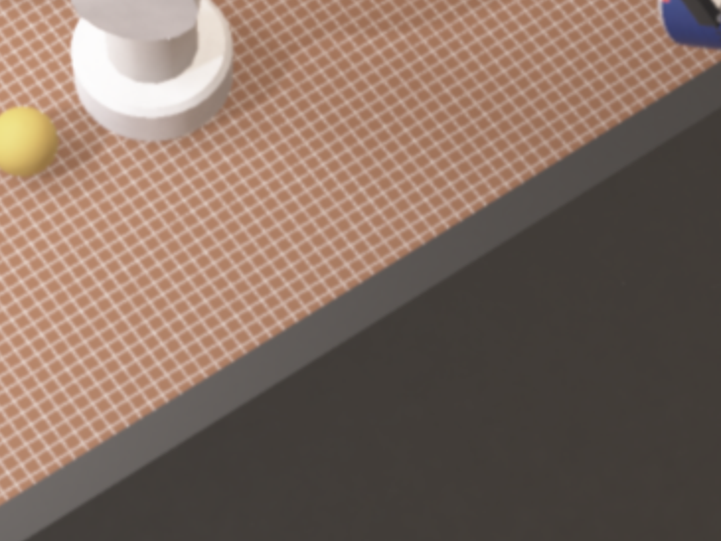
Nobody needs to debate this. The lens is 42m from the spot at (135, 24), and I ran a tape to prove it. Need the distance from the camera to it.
42m can't be right. It looks like about 1.99m.
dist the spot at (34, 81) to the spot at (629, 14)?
0.35m.
